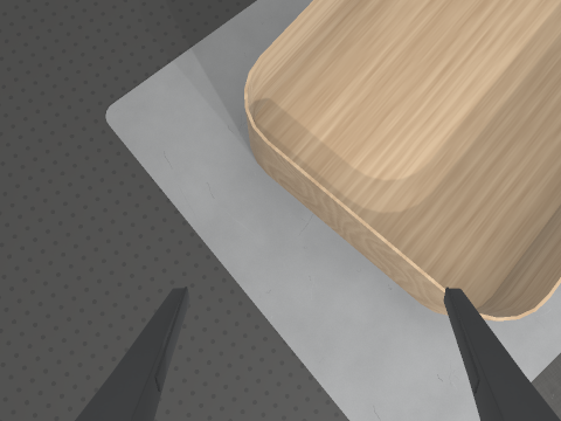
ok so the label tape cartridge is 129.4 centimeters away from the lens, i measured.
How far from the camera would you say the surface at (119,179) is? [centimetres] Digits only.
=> 38.9
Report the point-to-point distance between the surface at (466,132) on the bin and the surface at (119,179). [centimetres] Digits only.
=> 27.9
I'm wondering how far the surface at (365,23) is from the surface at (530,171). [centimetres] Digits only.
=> 18.2
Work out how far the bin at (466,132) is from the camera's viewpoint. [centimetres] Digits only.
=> 39.6
